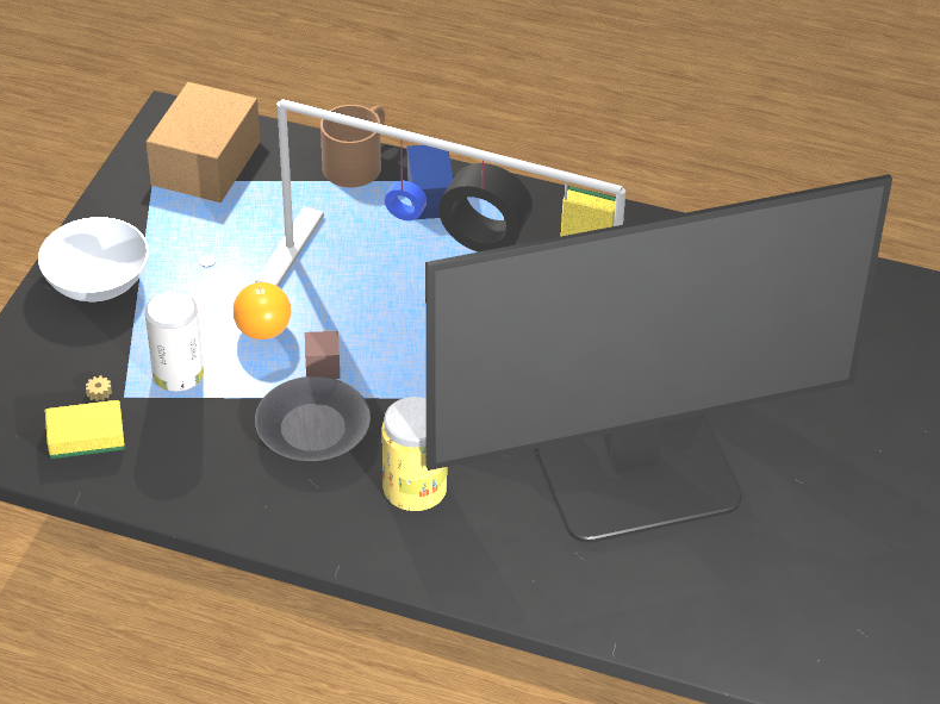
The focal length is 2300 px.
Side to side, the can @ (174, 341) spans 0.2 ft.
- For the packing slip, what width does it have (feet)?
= 0.2
